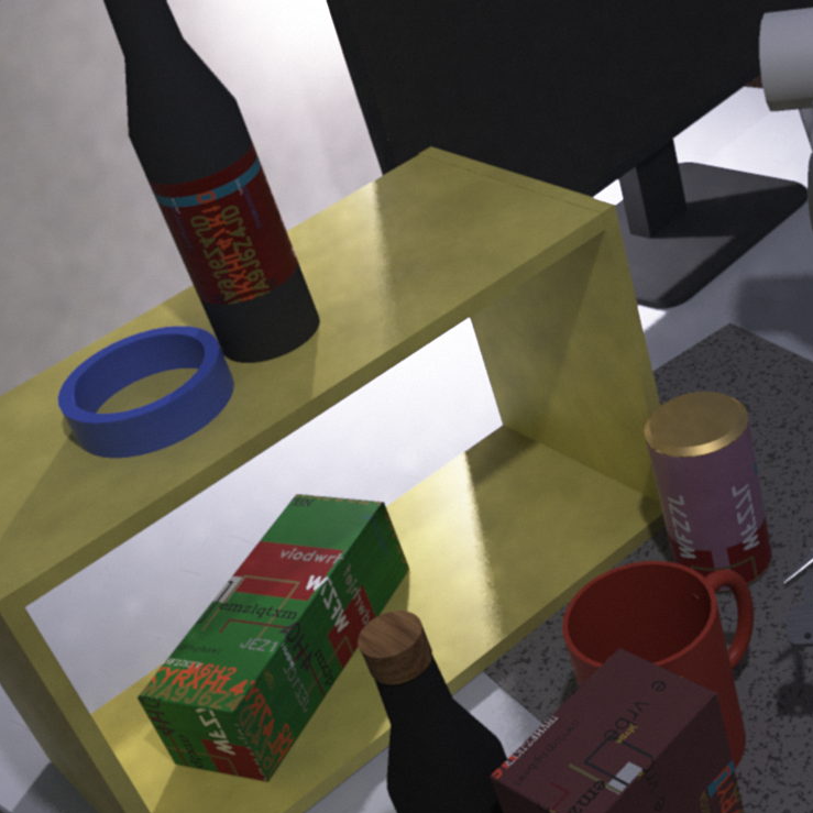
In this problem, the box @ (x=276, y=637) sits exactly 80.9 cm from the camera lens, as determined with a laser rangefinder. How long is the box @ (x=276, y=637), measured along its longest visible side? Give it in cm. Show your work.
Depth = 80.9 cm, as given
Endpoints: (182, 765), (384, 505)
Size in the image = sqrt((384 - 182)^2 + (765 - 505)^2) = 329 px
Focal length ≈ 1480 px
Real size = depth * size in the image / focal length = 80.9 * 329 / 1480 = 18.0 cm
